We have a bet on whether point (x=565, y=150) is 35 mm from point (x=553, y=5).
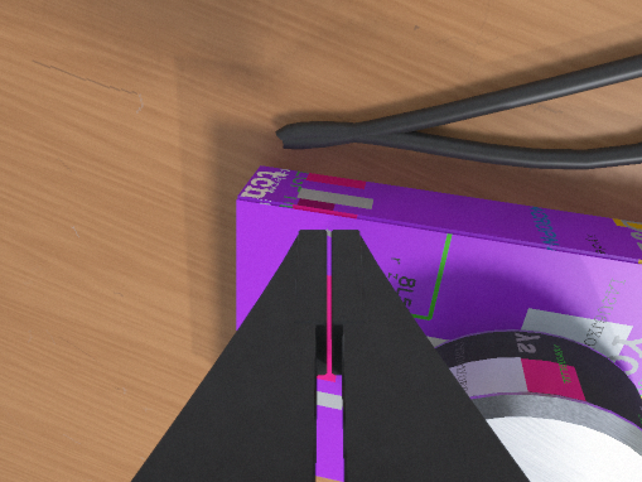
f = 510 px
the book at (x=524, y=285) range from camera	158 mm
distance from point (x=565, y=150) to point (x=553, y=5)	43 mm
